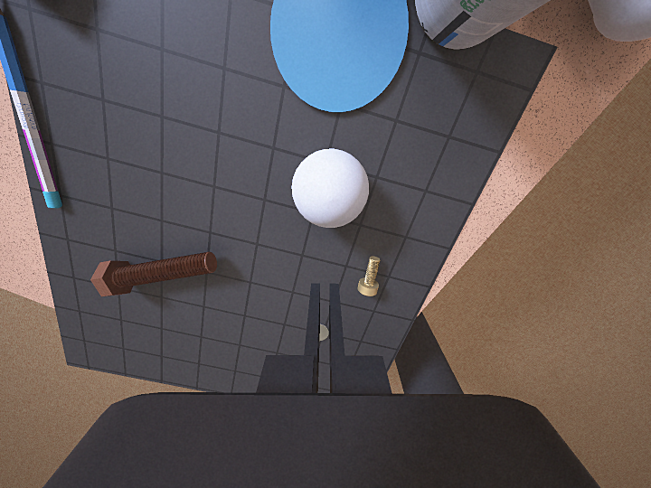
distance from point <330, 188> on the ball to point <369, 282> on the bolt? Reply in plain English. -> The distance from point <330, 188> on the ball to point <369, 282> on the bolt is 111 mm.
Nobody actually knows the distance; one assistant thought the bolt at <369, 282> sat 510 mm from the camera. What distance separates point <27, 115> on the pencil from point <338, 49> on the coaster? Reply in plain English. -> Straight-line distance, point <27, 115> on the pencil to point <338, 49> on the coaster: 237 mm.
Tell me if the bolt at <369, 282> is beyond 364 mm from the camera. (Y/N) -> N
